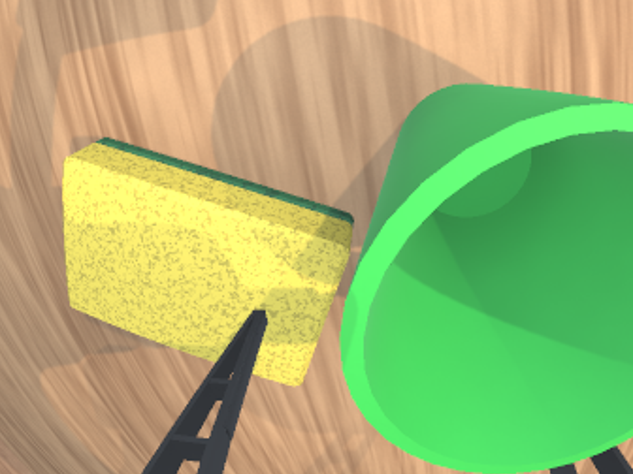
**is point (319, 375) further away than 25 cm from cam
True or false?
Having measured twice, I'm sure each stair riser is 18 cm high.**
false

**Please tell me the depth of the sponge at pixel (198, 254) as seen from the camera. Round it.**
13 cm

